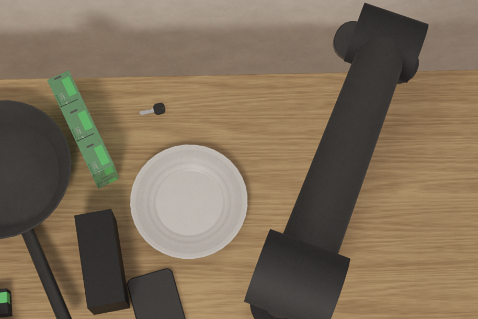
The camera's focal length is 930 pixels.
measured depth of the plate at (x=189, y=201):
1.6 meters
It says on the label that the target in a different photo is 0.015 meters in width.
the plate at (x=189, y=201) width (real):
0.2 meters
